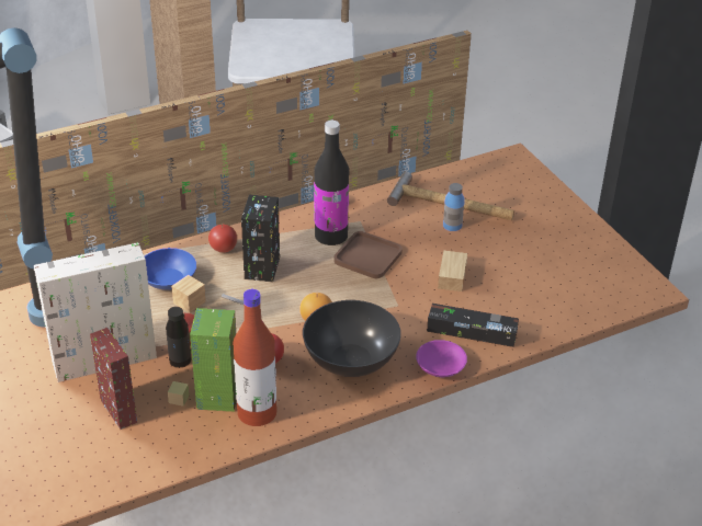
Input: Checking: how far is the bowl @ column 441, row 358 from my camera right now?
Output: 249cm
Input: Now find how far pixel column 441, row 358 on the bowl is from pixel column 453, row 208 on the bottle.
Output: 43cm
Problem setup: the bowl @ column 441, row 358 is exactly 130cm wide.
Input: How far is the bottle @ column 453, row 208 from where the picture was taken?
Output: 278cm
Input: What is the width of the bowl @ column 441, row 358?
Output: That 130cm doesn't fit this picture. I'd estimate 10cm.
